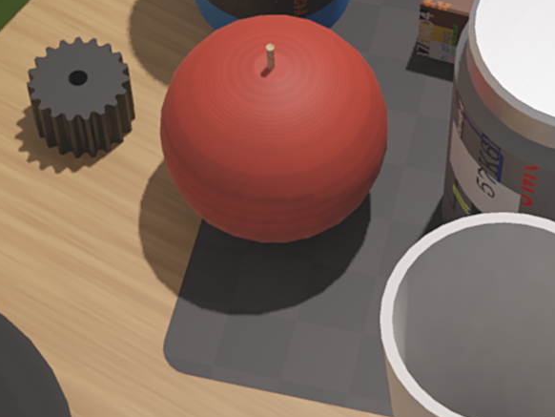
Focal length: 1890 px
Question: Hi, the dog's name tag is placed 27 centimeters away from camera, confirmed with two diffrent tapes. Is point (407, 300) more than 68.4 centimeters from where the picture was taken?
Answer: no

